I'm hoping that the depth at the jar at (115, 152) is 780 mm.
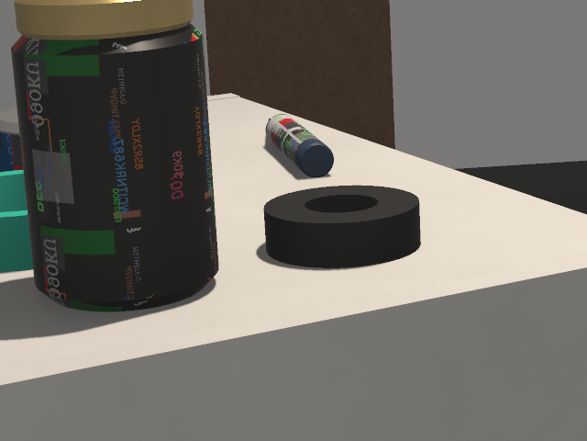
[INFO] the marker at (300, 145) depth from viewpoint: 799 mm
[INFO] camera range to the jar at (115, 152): 570 mm
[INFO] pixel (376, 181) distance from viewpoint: 781 mm
